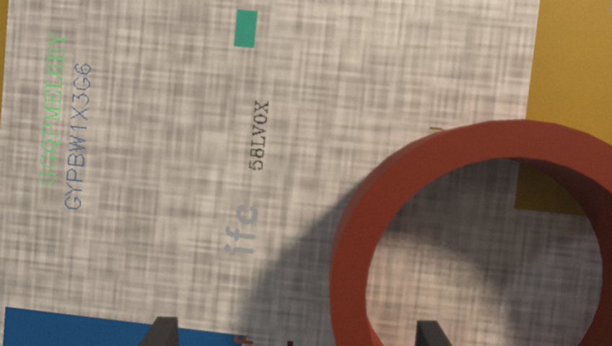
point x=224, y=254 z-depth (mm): 142
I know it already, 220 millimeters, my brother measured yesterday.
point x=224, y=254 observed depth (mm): 220
